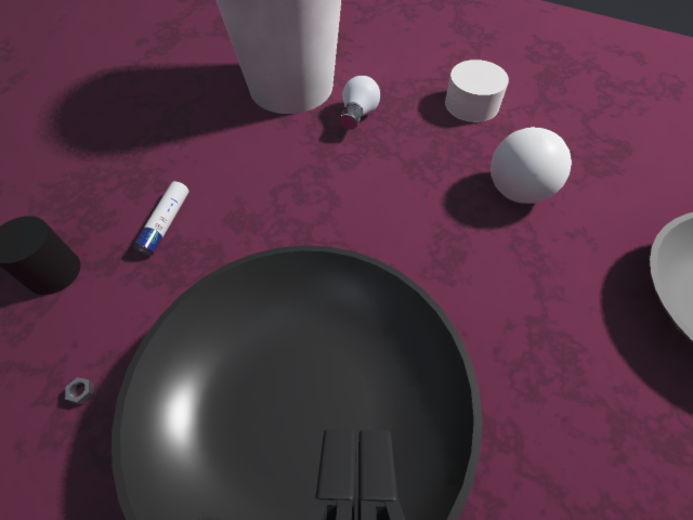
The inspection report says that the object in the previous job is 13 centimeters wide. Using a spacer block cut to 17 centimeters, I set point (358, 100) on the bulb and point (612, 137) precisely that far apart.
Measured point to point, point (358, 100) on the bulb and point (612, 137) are 17 centimeters apart.
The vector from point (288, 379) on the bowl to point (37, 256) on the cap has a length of 13 centimeters.
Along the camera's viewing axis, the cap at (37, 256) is 21 centimeters out.
